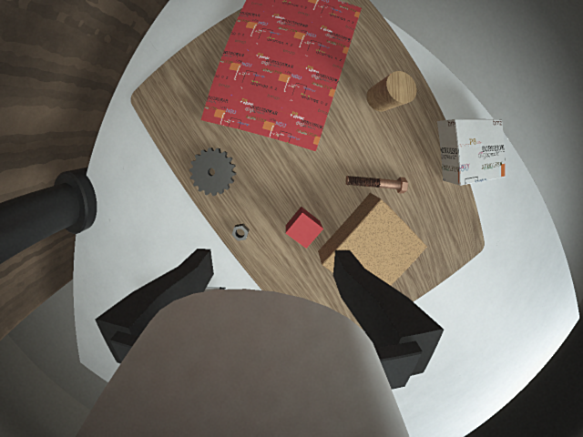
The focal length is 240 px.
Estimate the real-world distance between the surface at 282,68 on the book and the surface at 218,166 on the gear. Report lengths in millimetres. 117 millimeters
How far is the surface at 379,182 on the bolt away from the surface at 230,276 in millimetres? 203 millimeters
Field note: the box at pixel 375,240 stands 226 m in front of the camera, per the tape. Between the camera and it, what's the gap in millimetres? About 226 millimeters, going by the photo. Is 226 m a typo?
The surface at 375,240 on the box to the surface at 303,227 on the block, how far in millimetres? 73 millimeters
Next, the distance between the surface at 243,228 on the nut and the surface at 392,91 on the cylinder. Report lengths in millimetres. 196 millimeters
